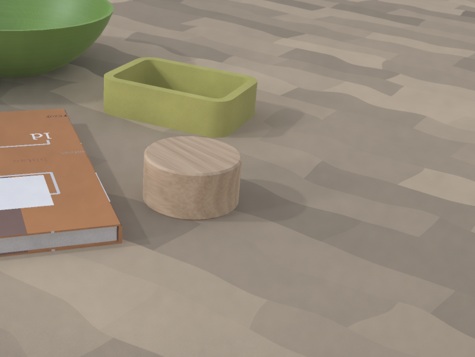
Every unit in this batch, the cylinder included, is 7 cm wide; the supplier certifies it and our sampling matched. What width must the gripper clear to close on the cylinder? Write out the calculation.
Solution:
Real size ~ 7.0 cm, as given
There's nothing to calculate: the width is 7.0 cm.
